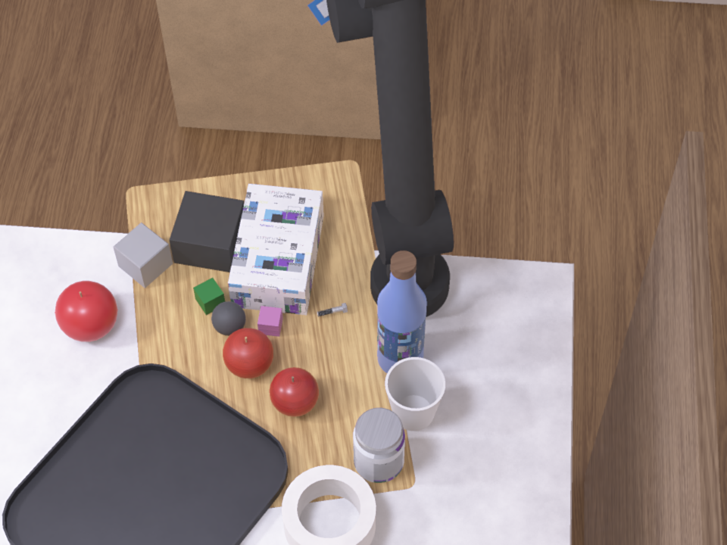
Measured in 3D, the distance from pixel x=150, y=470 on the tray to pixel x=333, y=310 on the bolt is 0.3 metres.
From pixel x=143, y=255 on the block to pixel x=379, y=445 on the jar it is 0.4 metres.
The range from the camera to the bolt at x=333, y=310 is 1.9 metres.
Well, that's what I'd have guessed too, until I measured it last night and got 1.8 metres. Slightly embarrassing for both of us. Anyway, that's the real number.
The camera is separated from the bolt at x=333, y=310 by 1.8 metres.
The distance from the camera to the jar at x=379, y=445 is 1.6 metres.
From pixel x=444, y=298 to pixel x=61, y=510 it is 0.5 metres.
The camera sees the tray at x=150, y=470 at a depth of 1.7 metres.
